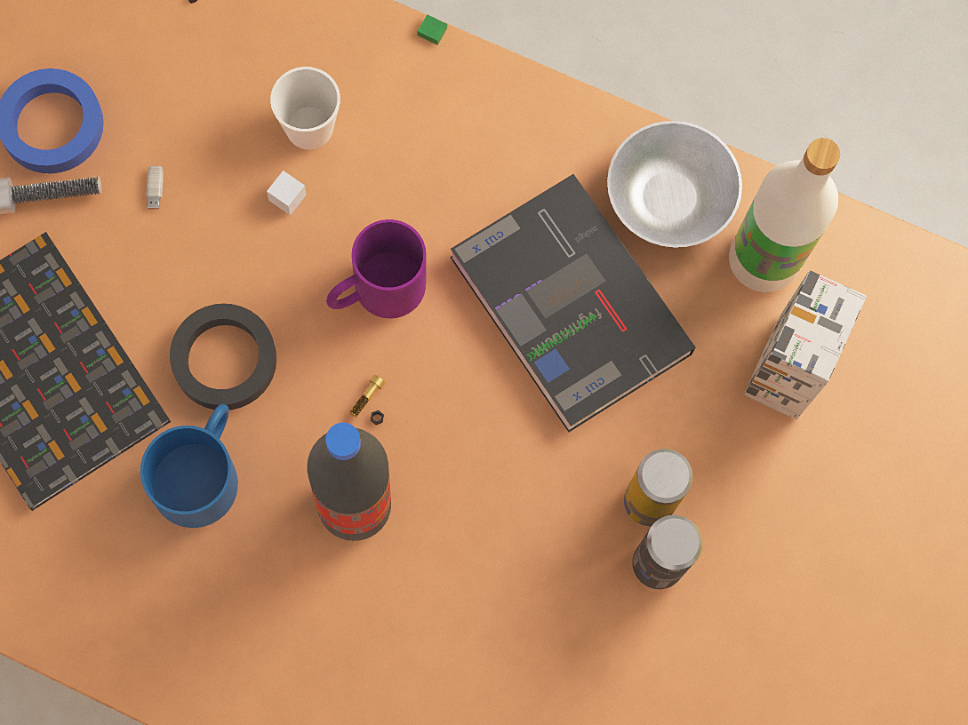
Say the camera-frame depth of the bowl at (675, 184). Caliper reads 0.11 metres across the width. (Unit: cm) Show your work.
True size = 11.0 cm (given)
Edge pixels: (607, 183), (741, 183)
Apparent size = 741 - 607 = 134 px
Focal length: about 1890 px
Distance from the camera = focal length * true size / apparent size = 1890 * 11.0 / 134 = 155.1 cm
